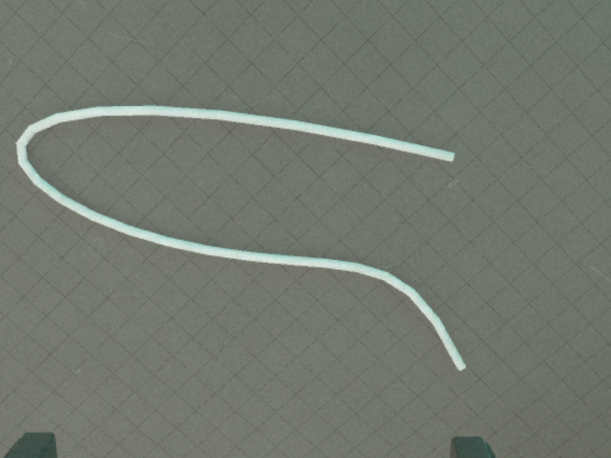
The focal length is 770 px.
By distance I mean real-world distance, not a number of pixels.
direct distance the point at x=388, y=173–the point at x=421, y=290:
6.6 centimetres
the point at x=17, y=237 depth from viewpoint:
39.7 centimetres
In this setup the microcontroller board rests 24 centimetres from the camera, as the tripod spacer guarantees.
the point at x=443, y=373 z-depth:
41.6 centimetres
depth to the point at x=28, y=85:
37.4 centimetres
